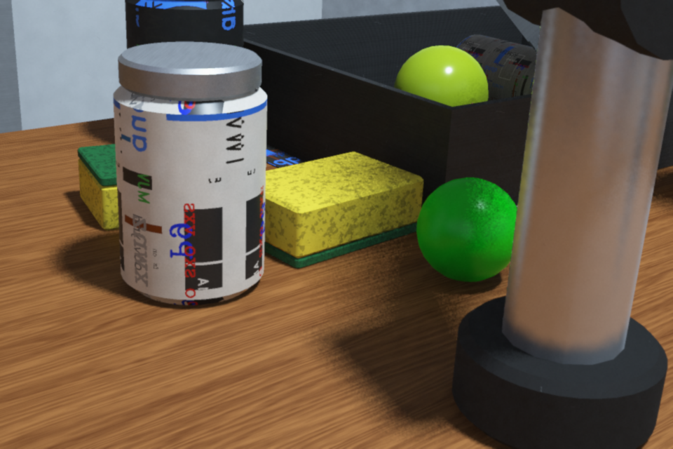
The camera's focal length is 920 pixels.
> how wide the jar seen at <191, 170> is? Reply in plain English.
Close to 2.9 inches.
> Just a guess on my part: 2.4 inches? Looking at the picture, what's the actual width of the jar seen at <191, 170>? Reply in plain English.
The jar seen at <191, 170>: about 2.9 inches.
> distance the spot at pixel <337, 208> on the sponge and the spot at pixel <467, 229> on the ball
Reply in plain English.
Just about 3.2 inches.
